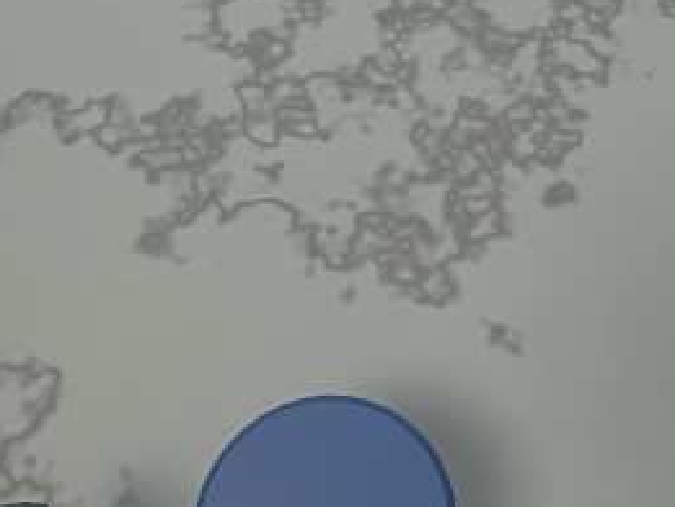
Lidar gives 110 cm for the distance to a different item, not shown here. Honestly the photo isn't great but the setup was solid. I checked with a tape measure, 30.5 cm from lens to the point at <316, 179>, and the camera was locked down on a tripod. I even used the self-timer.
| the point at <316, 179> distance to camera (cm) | 30.5 |
